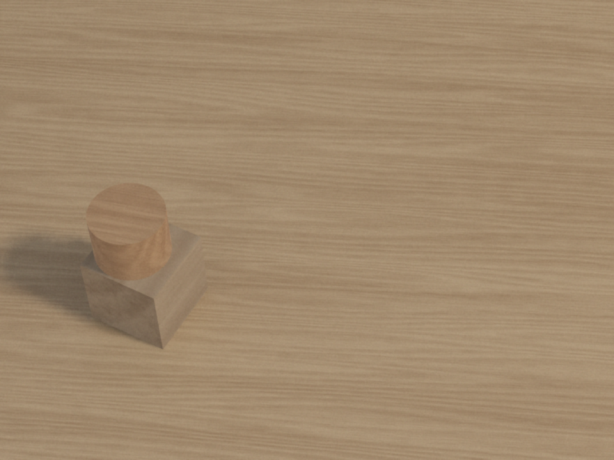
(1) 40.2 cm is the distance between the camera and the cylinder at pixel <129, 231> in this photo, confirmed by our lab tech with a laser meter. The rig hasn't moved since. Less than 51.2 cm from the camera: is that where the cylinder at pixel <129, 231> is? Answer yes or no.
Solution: yes
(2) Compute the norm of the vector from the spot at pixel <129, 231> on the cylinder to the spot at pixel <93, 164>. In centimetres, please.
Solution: A string stretched from the spot at pixel <129, 231> on the cylinder to the spot at pixel <93, 164> would measure 7.5 cm.
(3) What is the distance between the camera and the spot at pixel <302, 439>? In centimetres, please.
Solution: The range from the camera to the spot at pixel <302, 439> is 40.6 cm.
